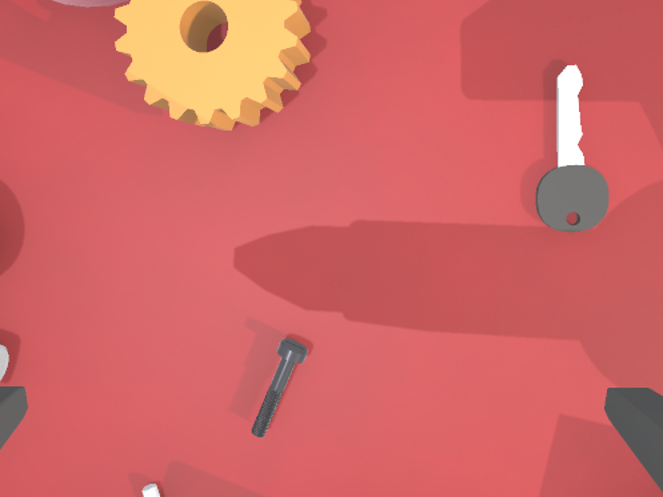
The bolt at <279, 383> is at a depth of 18 cm.
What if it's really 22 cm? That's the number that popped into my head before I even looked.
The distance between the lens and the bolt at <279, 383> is 18 cm.
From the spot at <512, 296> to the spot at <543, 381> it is 3 cm.
